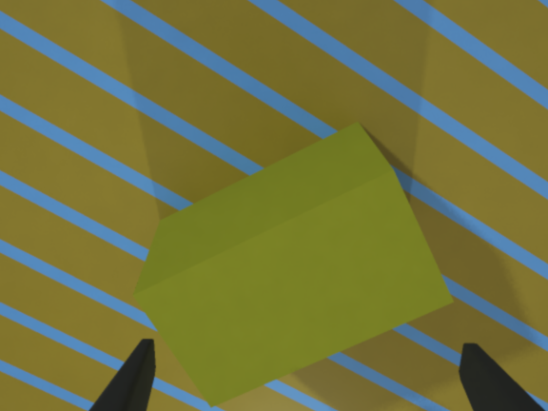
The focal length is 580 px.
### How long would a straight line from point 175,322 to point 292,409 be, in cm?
9.5

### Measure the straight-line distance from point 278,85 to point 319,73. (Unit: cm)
1.3

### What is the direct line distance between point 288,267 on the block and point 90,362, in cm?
10.8

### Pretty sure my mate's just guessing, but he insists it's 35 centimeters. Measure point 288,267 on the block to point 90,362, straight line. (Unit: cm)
10.8

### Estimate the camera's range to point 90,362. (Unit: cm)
21.7

